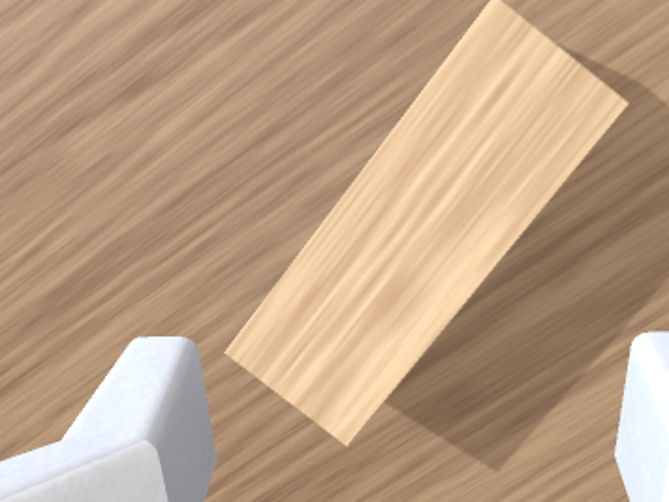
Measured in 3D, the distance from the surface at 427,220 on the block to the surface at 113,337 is 10 centimeters.
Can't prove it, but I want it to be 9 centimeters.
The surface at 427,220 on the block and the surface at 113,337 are 10 centimeters apart.
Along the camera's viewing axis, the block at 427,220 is 15 centimeters out.
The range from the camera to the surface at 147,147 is 20 centimeters.
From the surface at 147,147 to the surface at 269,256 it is 4 centimeters.
